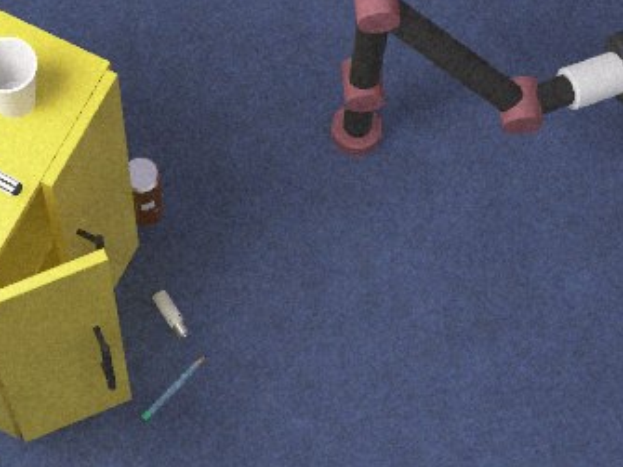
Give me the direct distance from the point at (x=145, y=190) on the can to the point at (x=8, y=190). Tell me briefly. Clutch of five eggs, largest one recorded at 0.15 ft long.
Roughly 1.6 ft.
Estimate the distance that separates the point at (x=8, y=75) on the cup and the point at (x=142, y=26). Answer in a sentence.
The distance is about 2.2 ft.
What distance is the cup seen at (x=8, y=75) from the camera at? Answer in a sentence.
It's roughly 7.3 ft from the lens.
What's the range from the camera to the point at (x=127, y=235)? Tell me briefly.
Close to 8.7 ft.
